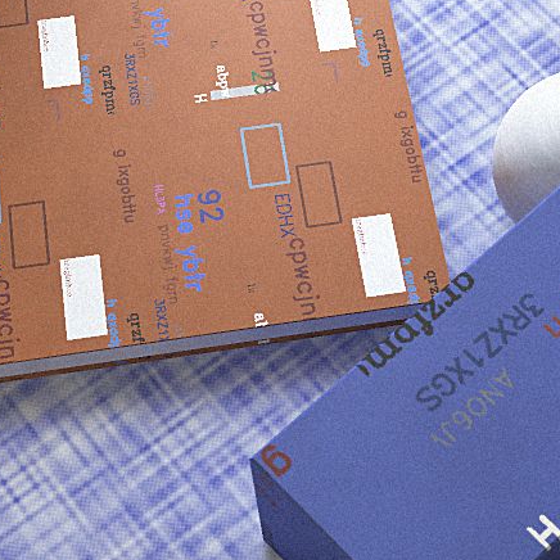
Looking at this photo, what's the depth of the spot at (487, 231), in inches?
about 16.8 inches
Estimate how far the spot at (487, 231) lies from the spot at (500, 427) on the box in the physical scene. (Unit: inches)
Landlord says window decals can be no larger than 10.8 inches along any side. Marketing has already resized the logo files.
about 4.9 inches
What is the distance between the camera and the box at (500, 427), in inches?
about 12.4 inches
